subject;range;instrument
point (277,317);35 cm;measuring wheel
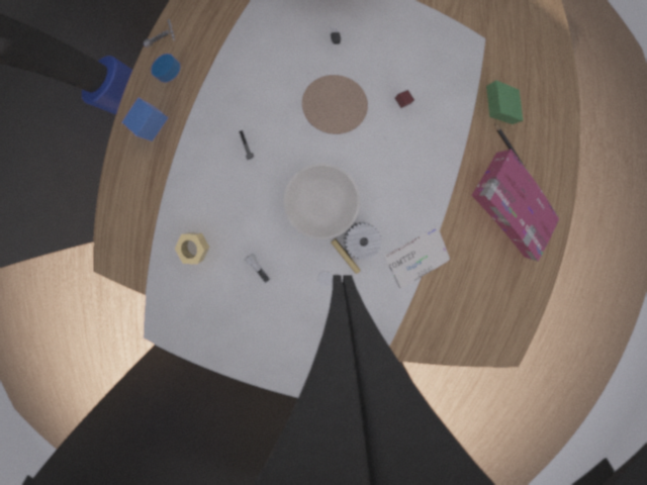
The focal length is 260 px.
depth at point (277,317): 35 cm
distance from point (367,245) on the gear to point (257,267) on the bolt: 14 cm
